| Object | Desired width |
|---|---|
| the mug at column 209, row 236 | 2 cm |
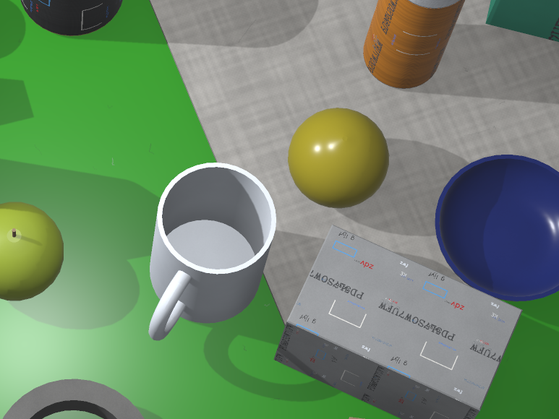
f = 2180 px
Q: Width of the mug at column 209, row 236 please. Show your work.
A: Depth ≈ 136.4 cm
Edge pixels: (153, 246), (265, 262)
Span in the image = √((265 - 153)² + (262 - 246)²) = 113 px
Actual span = depth · span in the image / focal length = 136.4 · 113 / 2180 = 7.1 cm
